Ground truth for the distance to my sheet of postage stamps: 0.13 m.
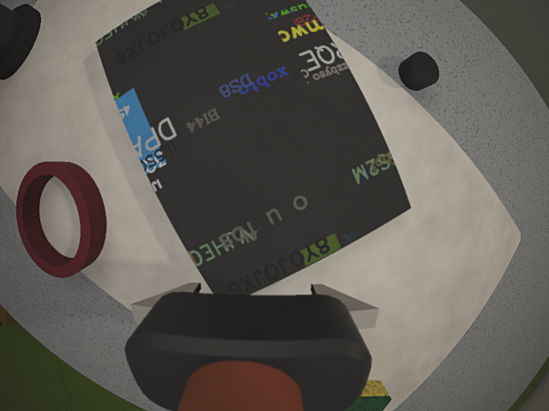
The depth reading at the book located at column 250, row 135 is 0.154 m.
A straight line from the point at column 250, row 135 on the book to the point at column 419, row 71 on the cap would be 0.14 m long.
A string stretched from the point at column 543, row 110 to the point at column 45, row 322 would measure 0.678 m.
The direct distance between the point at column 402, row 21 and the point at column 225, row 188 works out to 0.215 m.
